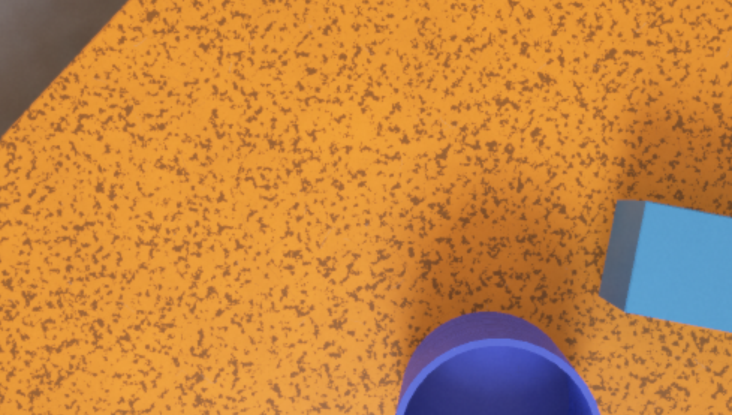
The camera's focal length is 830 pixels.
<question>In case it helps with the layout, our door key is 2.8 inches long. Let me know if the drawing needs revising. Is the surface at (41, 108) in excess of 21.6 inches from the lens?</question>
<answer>No.</answer>
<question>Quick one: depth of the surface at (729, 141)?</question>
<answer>15.7 inches.</answer>
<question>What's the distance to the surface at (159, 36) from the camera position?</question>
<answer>16.6 inches.</answer>
